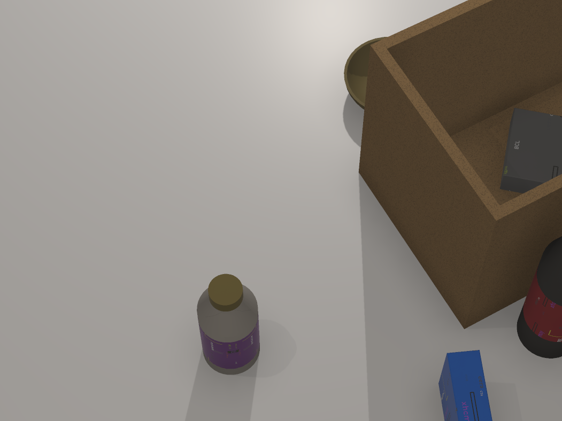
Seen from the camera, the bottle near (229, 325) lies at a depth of 45 inches.
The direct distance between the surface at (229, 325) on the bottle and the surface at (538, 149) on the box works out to 15 inches.
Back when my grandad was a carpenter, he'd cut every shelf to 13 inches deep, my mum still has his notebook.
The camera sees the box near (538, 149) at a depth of 51 inches.
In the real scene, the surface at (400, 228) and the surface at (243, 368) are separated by 8 inches, point to point.
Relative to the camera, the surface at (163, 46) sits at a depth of 55 inches.
